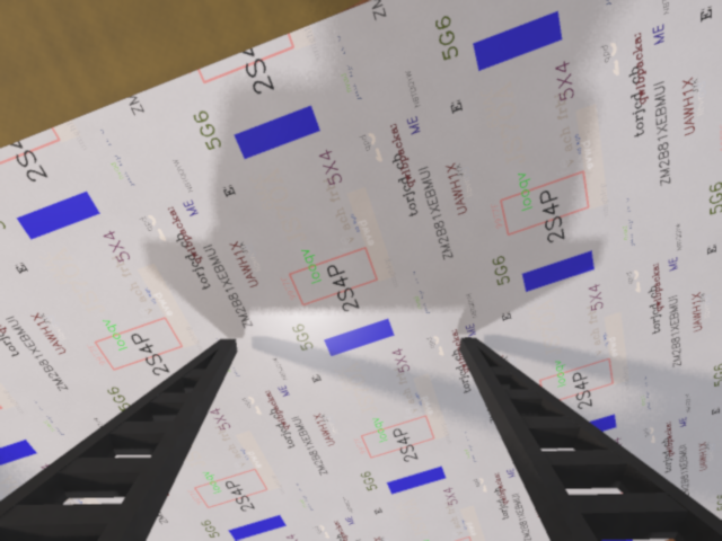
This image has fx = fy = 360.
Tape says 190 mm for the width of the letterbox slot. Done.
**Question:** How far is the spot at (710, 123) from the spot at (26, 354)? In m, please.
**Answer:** ~0.199 m

